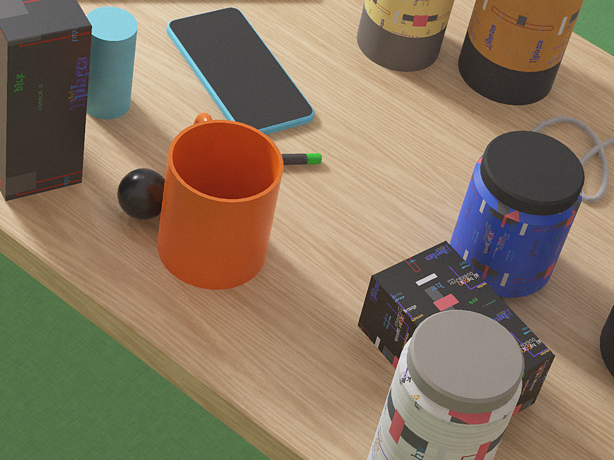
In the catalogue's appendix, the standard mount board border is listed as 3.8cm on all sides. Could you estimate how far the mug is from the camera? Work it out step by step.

Physical span ≈ 12.7 cm
Edge pixels: (200, 287), (233, 121)
Span in the image = √((233 - 200)² + (287 - 121)²) = 169 px
Focal length ≈ 1530 px
Depth = focal length × physical span / span in the image = 1530 × 12.7 / 169 = 115.0 cm
